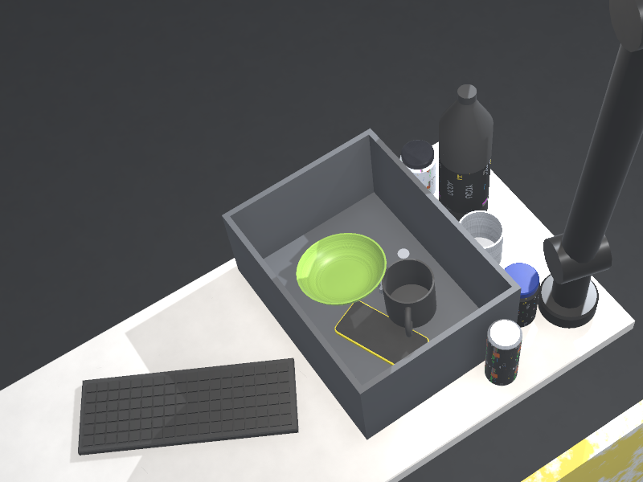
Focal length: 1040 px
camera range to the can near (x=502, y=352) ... 1.6m
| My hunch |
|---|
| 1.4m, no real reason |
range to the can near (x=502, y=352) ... 1.6m
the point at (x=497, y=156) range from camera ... 3m
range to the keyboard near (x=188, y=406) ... 1.7m
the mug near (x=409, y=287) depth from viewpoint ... 1.8m
